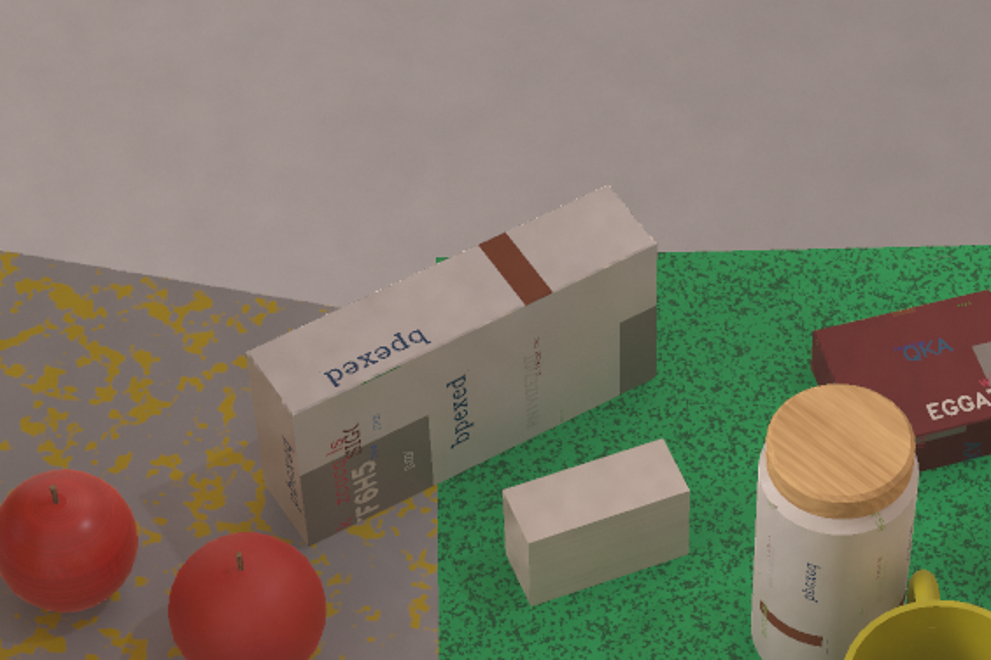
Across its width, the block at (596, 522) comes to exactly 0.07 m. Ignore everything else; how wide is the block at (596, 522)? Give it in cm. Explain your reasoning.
Physical span = 7.0 cm (as stated)
There's nothing to calculate: the width is 7.0 cm.
